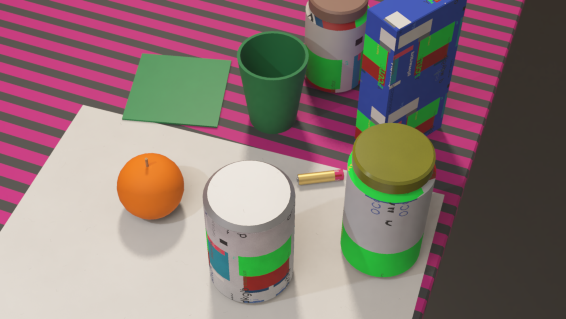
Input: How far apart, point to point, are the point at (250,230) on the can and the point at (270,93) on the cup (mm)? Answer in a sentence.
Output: The straight-line distance between the point at (250,230) on the can and the point at (270,93) on the cup is 196 mm.
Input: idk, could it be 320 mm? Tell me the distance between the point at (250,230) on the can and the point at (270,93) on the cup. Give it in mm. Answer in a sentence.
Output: Measured point to point, the point at (250,230) on the can and the point at (270,93) on the cup are 196 mm apart.
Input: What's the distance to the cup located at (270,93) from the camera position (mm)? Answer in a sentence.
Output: The cup located at (270,93) is at a depth of 852 mm.
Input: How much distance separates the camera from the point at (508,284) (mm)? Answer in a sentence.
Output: The camera is separated from the point at (508,284) by 1902 mm.
